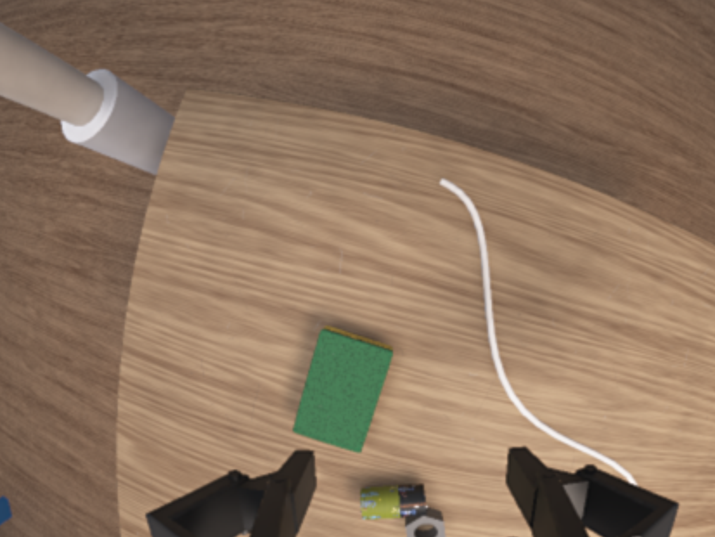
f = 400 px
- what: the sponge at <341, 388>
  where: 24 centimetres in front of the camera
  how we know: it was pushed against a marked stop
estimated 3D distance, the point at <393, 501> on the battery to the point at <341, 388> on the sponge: 8.6 centimetres
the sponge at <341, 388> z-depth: 24 centimetres
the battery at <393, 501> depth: 23.4 centimetres
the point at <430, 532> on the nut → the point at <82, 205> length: 101 centimetres
